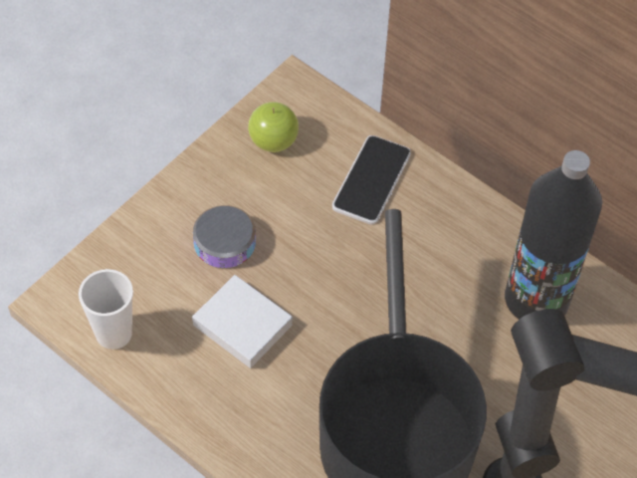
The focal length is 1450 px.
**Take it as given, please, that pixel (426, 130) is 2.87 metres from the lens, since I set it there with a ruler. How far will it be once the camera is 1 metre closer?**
Going by the figure you gave, it's 1.87 metres.

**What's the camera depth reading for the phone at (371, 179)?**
The camera is 2.29 metres from the phone at (371, 179).

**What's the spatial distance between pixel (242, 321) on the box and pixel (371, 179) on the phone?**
0.33 metres

